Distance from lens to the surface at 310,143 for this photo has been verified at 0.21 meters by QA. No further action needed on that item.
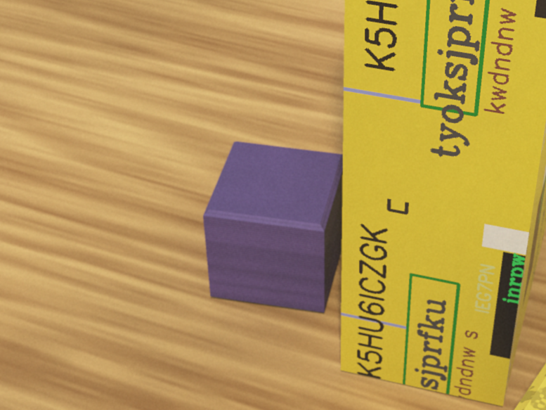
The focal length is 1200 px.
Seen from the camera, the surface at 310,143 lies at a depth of 0.21 meters.
